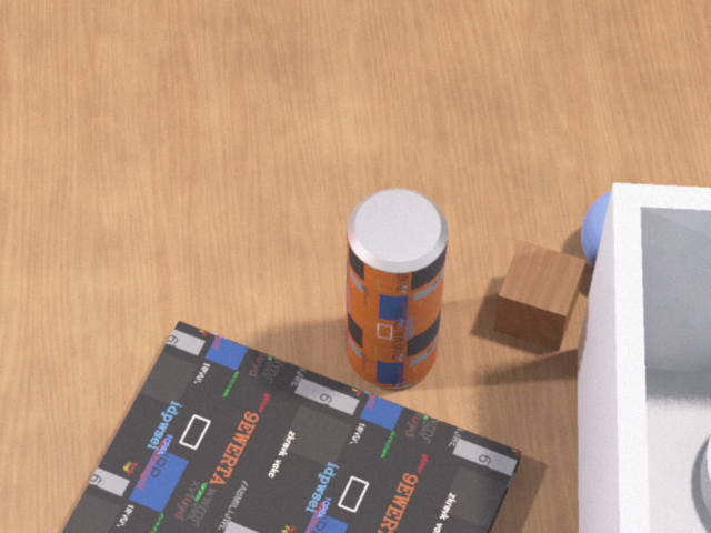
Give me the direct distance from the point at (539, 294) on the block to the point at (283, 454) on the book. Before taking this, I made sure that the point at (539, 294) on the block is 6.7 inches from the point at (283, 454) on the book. 6.7 inches
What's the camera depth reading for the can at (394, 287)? approx. 39.5 inches
